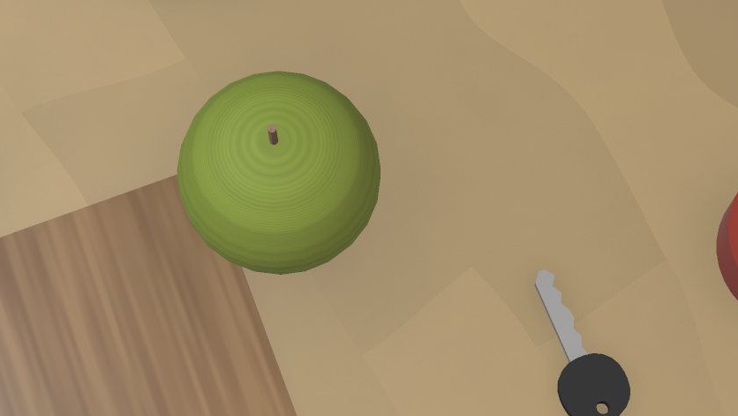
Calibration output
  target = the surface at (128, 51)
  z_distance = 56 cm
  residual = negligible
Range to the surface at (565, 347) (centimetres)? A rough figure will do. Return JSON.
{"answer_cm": 52}

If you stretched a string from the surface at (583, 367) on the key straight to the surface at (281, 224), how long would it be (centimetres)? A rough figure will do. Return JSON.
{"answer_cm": 11}

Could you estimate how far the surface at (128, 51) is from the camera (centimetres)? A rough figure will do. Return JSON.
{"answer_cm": 56}

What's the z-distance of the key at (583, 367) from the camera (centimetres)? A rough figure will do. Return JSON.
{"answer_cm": 52}

